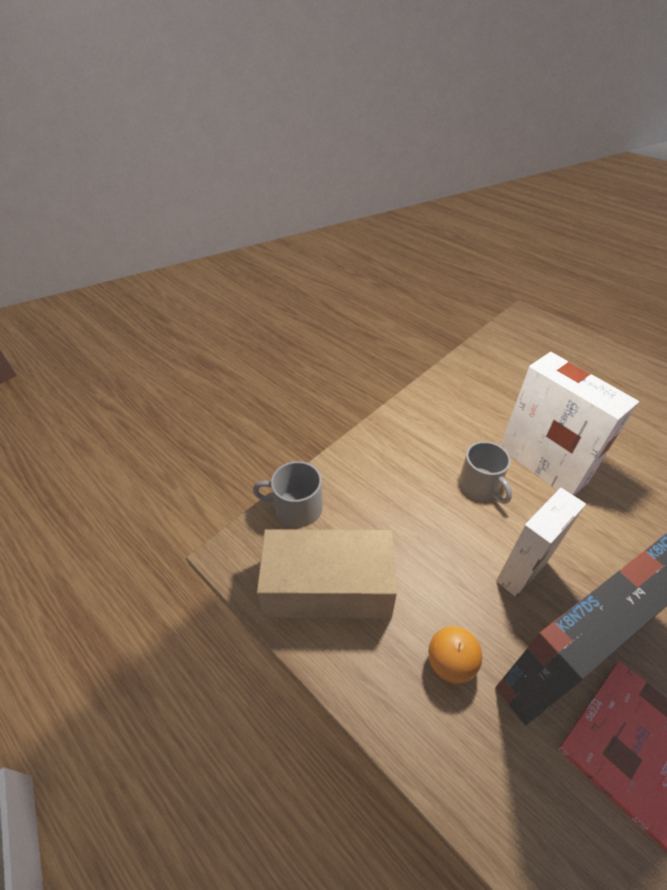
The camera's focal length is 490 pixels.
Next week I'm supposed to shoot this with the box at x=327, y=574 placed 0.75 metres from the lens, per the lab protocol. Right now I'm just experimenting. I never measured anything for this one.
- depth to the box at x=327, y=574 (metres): 0.704
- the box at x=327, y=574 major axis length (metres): 0.194
